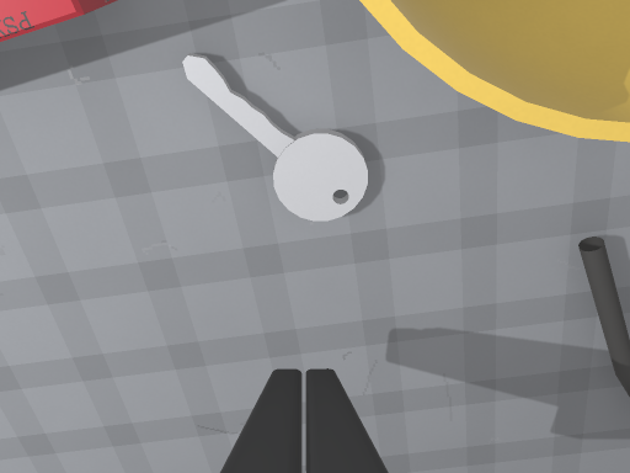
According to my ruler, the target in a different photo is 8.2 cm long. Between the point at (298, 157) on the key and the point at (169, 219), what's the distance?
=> Roughly 3.8 cm.
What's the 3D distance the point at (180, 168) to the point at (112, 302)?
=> Roughly 4.6 cm.
